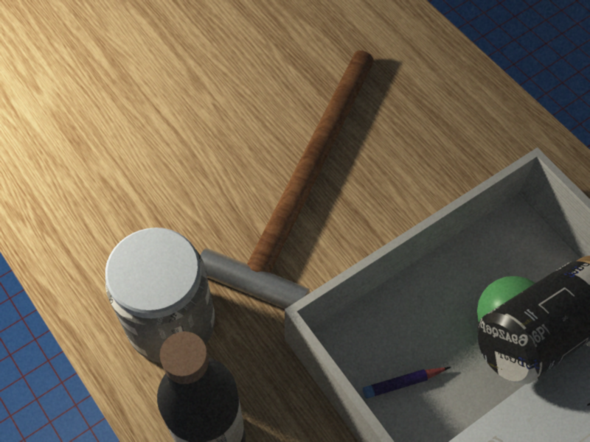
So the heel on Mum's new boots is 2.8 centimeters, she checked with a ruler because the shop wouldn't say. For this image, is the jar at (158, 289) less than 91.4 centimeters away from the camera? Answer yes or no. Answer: yes
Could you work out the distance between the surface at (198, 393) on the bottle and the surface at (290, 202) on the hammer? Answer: 30.1 centimeters
